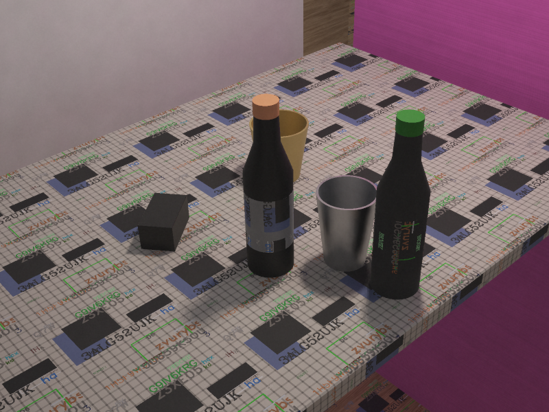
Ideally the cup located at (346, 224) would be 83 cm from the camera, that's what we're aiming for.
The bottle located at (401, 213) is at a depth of 80 cm.
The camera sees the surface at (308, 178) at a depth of 109 cm.
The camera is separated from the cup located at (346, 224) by 86 cm.
